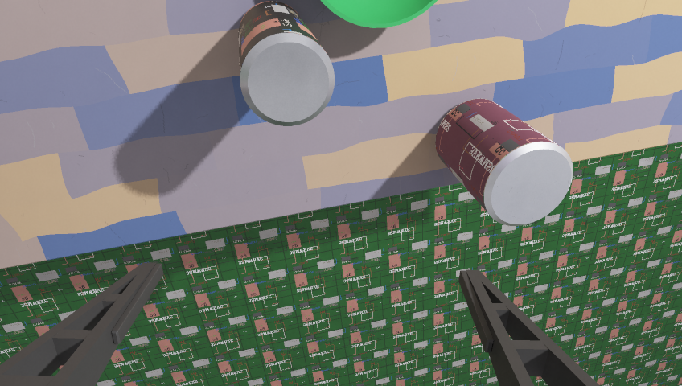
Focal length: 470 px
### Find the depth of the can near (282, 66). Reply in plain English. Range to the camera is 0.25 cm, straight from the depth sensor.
It looks closer to 0.253 metres, so I'd double-check that 0.25 cm.

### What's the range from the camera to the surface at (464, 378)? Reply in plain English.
Looks like 1.949 metres.

